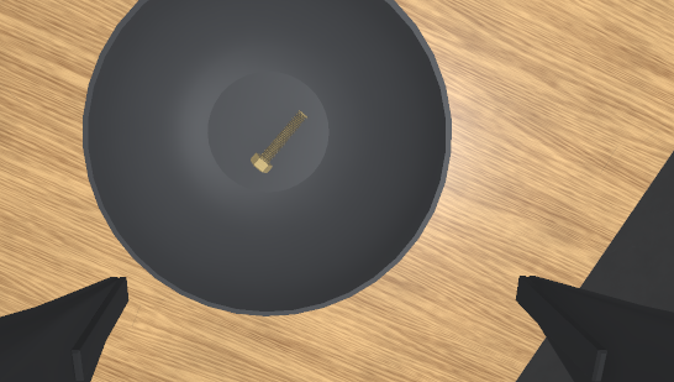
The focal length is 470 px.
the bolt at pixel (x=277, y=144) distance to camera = 30.2cm
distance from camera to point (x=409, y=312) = 35.8cm
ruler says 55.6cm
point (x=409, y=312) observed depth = 55.6cm
